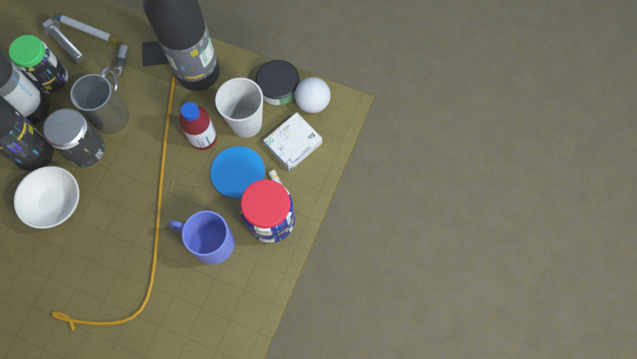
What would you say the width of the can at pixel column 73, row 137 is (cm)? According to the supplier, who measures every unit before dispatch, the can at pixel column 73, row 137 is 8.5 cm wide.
8.5 cm
